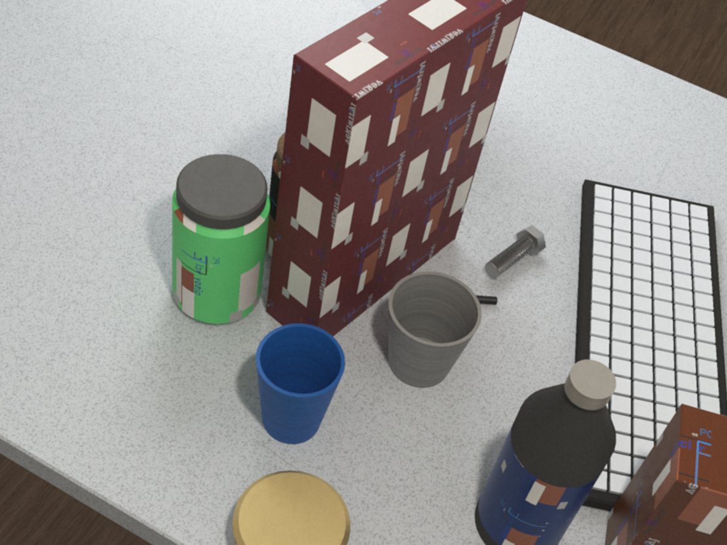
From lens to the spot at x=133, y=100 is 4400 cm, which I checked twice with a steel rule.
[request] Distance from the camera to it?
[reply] 4400 cm can't be right. It looks like about 108.5 cm.
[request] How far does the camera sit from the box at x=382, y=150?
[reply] 78.1 cm
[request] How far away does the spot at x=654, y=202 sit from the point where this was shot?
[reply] 106.7 cm
